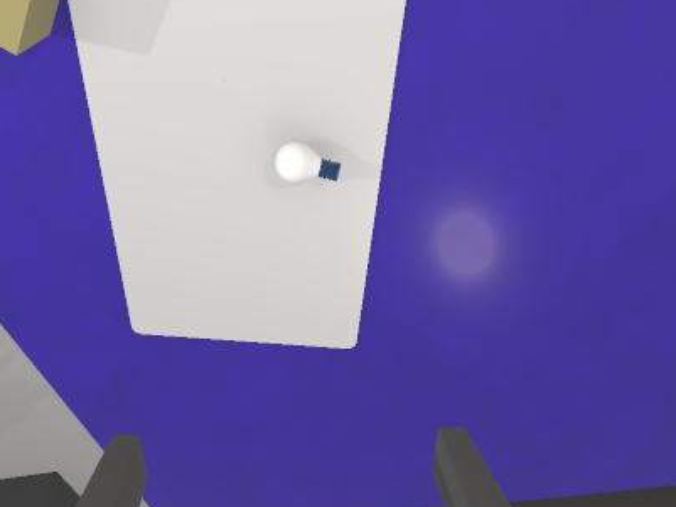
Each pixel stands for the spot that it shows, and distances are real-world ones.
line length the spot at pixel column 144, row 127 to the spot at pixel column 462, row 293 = 28.9 centimeters
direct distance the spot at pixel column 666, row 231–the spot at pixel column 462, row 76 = 20.8 centimeters
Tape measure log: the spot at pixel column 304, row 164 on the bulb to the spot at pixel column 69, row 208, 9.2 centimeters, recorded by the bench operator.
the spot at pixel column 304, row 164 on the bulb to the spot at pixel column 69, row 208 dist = 9.2 centimeters
